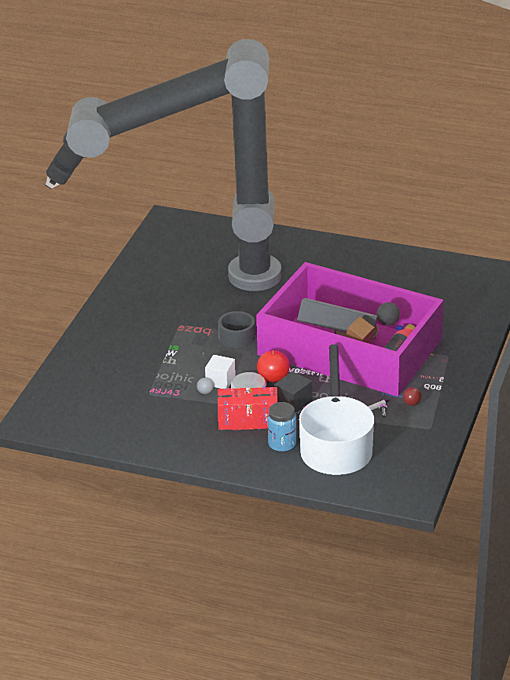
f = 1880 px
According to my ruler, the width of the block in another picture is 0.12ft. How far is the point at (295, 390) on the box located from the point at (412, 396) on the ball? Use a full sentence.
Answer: The vector from the point at (295, 390) on the box to the point at (412, 396) on the ball has a length of 0.9ft.
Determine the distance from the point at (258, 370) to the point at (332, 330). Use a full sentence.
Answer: Going straight from the point at (258, 370) to the point at (332, 330) covers 0.9ft.
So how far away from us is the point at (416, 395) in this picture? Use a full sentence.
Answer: The scene depth at the point at (416, 395) is 14.5ft.
